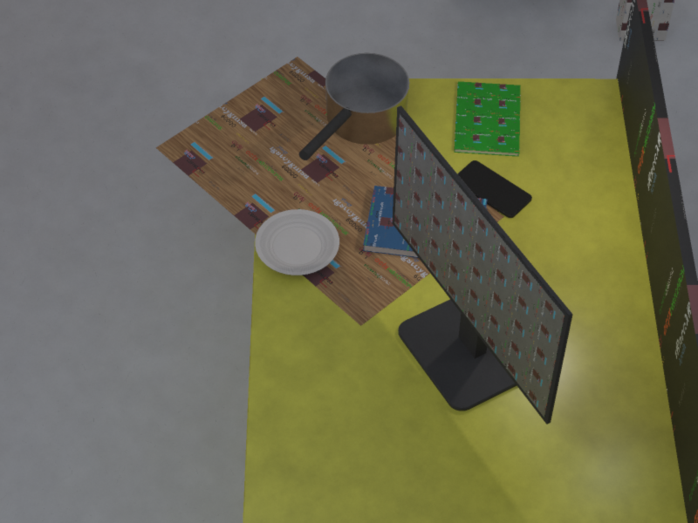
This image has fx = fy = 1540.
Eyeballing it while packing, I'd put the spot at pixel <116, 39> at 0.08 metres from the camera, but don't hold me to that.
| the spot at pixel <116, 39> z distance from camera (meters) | 4.21 |
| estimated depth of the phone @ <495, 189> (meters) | 3.05 |
